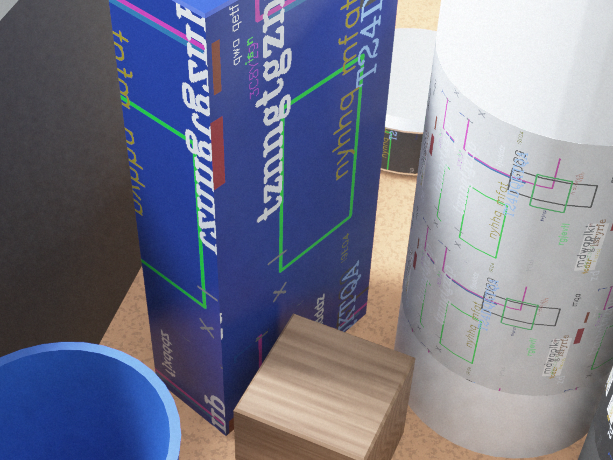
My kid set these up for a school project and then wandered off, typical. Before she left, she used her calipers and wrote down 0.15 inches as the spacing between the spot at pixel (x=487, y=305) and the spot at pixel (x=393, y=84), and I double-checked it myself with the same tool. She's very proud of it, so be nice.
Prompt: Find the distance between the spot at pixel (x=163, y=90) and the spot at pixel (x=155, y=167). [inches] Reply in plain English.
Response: It's about 1.3 inches.

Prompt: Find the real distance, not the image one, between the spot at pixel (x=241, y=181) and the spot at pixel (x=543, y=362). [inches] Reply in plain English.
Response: Around 4.8 inches, point to point.

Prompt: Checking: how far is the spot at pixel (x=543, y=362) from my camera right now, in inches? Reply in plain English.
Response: Roughly 13.8 inches.

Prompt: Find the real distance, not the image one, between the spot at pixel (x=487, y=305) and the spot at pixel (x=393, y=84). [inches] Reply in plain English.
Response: That 0.15 inches doesn't fit this picture. I'd estimate 7.5 inches.

